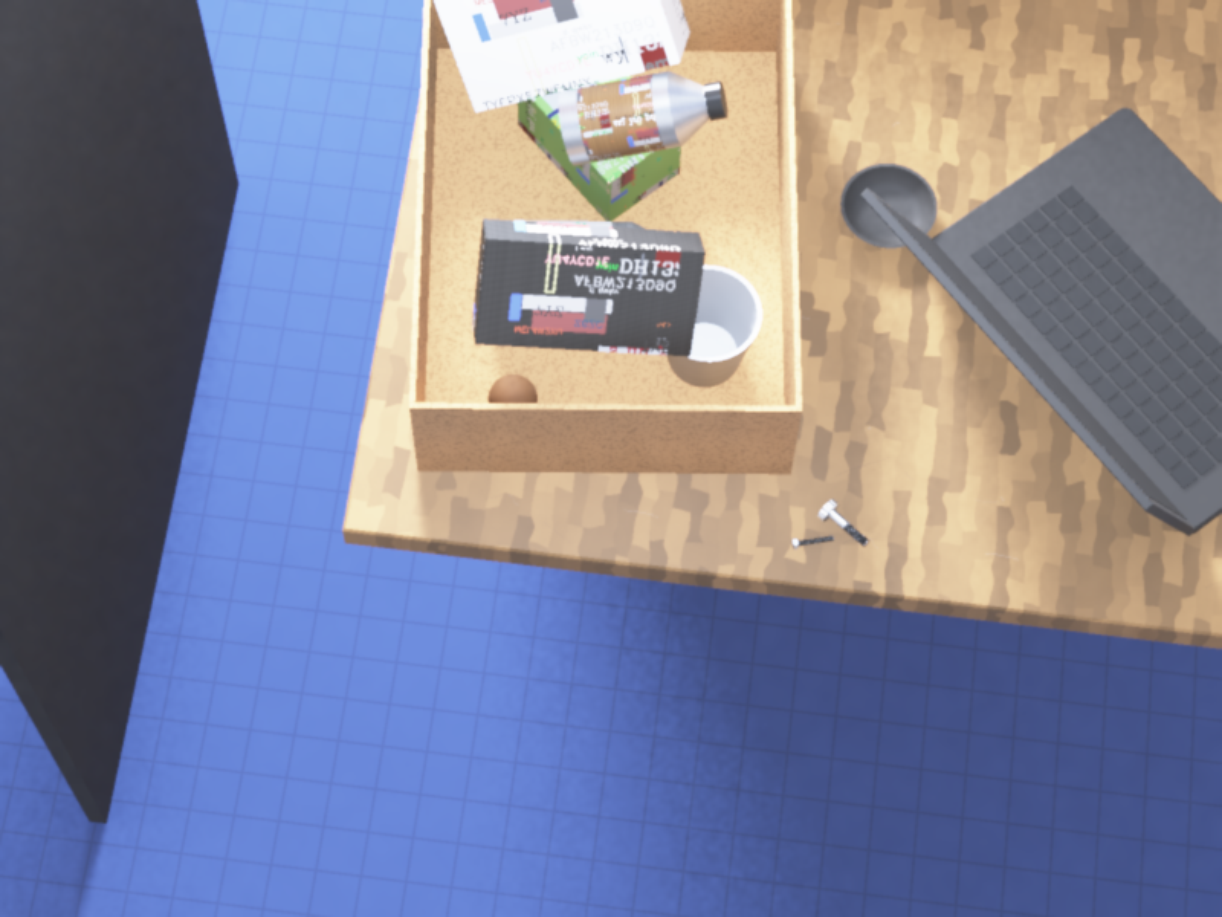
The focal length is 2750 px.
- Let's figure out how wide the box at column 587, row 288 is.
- 0.3 ft
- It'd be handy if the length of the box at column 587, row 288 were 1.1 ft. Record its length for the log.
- 0.6 ft
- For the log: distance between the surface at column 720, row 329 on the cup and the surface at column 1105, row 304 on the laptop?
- 1 ft
